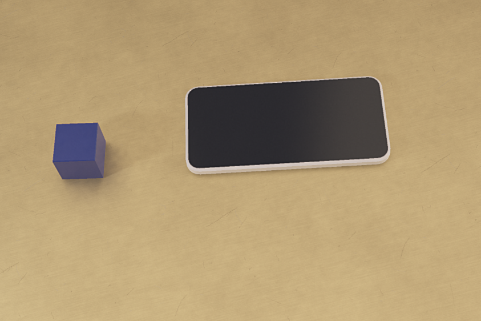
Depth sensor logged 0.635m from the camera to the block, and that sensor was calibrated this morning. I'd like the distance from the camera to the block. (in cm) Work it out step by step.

Depth = 63.5 cm, as given
There's nothing to calculate: the depth is 63.5 cm.
